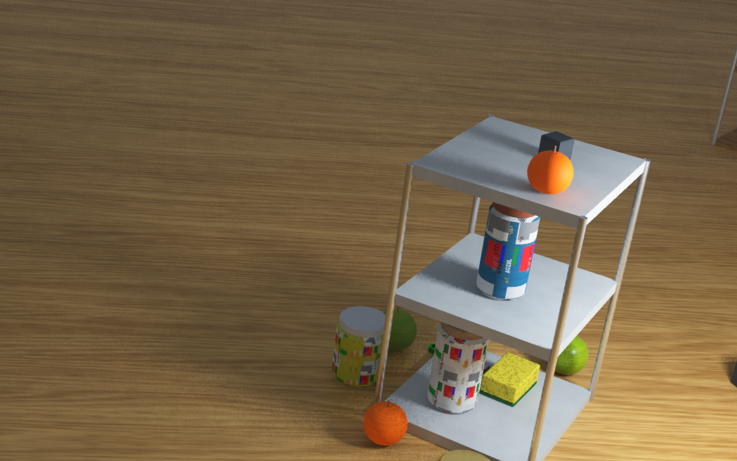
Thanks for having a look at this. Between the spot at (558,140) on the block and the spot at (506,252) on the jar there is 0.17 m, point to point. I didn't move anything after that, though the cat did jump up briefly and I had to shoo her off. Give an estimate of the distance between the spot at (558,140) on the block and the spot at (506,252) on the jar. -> Straight line: 0.17 m.
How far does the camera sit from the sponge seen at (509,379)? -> It's 1.78 m away.
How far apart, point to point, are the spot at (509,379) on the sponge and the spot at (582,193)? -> 0.37 m
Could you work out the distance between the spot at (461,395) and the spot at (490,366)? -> Straight line: 0.17 m.
